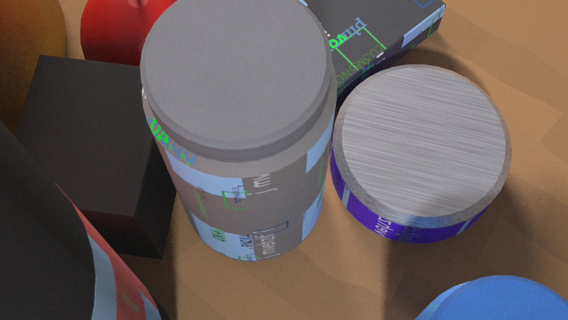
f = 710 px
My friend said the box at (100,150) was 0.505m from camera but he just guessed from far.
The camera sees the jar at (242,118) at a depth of 0.226m.
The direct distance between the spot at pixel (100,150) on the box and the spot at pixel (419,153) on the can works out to 0.144m.
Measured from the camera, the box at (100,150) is 0.301m away.
